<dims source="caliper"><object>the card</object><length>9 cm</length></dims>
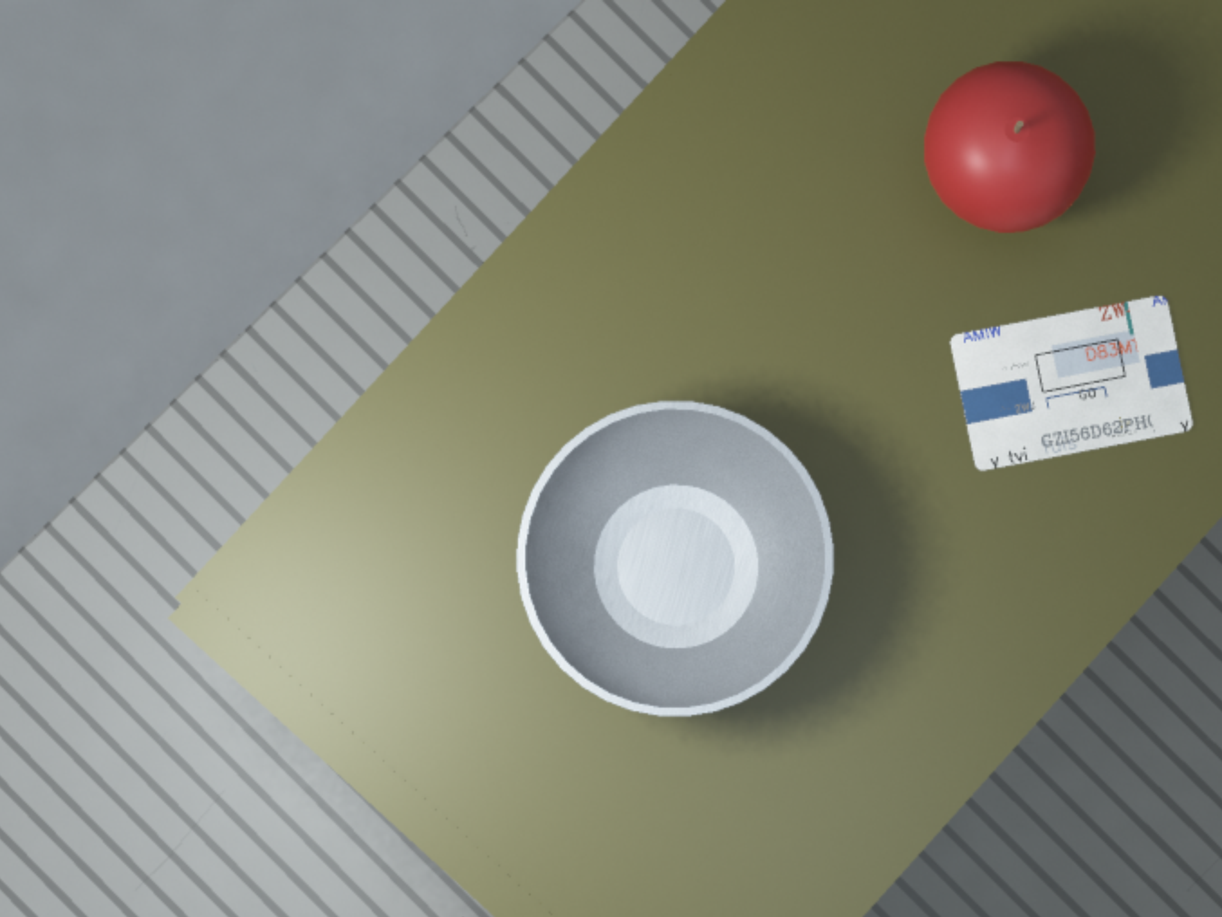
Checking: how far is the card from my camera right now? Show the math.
Physical size ≈ 9.0 cm (given)
Edges: (962, 404), (1180, 362)
Apparent size = √((1180 - 962)² + (404 - 362)²) = 222 px
Focal length ≈ 3120 px
Depth = focal length × physical size / apparent size = 3120 × 9.0 / 222 = 126.5 cm
